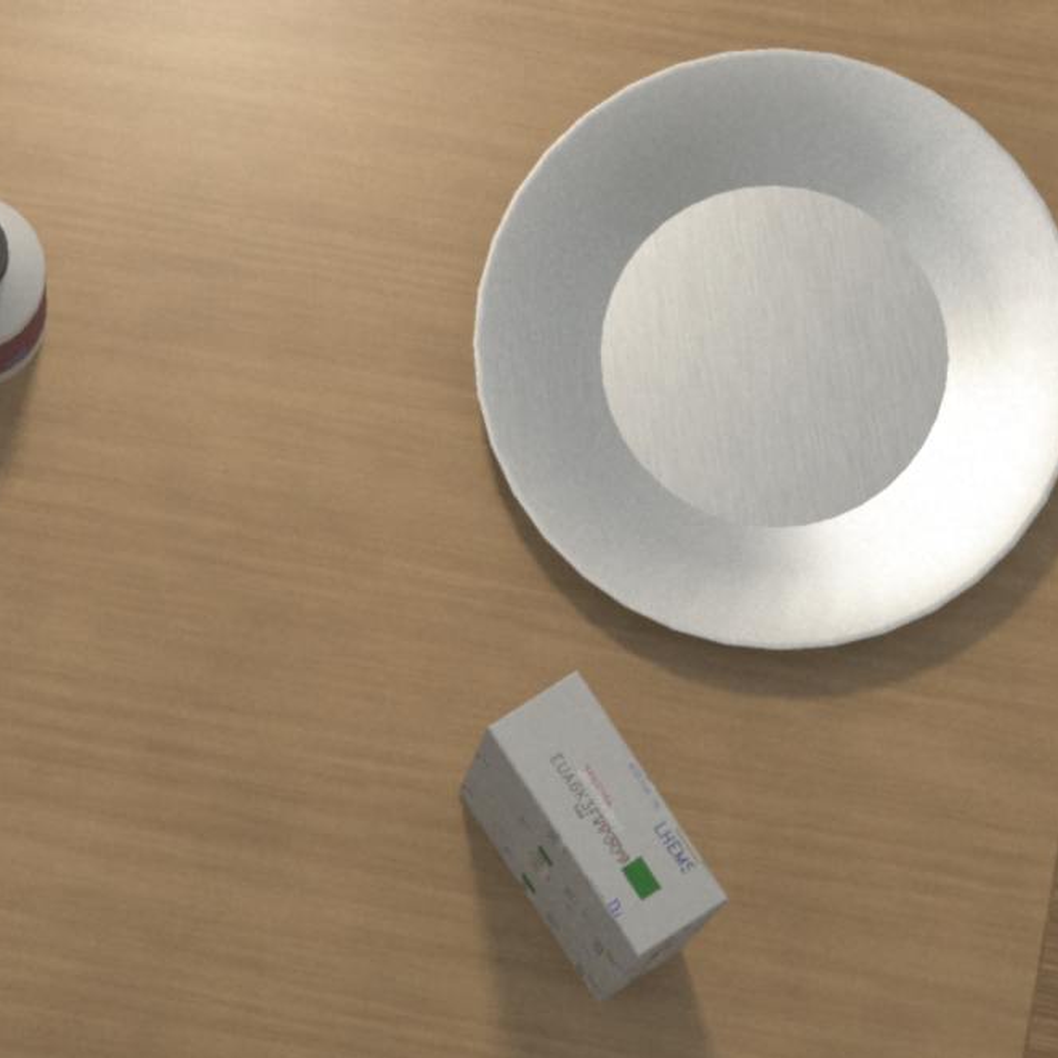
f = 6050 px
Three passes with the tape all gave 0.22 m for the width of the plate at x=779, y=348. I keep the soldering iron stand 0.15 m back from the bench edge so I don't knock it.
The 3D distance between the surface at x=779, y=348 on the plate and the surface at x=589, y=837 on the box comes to 0.27 m.
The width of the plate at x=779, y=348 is 0.22 m.
